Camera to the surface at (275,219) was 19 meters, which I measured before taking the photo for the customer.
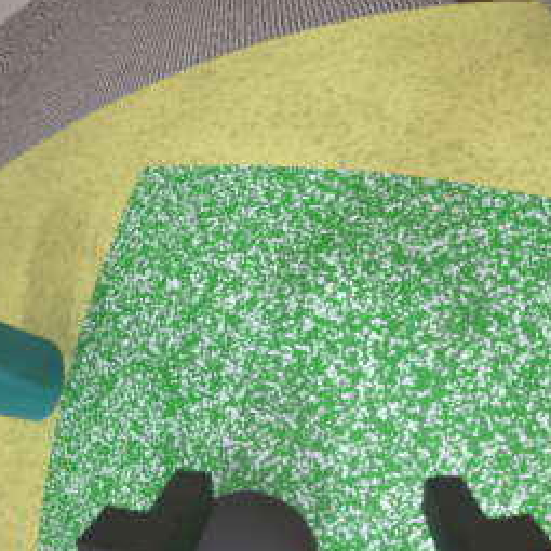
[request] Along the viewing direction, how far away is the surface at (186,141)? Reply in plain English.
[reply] Close to 0.33 meters.
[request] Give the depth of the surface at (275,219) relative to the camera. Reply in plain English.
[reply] 19 meters can't be right. It looks like about 0.268 meters.
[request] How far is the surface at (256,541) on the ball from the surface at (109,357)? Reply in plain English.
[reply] Roughly 0.175 meters in a straight line.
